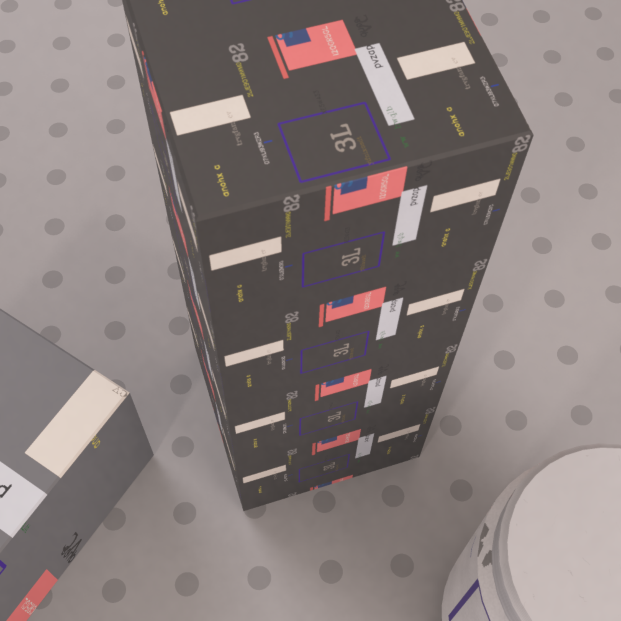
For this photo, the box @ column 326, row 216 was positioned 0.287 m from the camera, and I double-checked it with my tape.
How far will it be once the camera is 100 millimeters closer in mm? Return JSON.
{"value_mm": 187}

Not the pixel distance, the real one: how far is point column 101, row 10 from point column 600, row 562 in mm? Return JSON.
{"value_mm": 517}

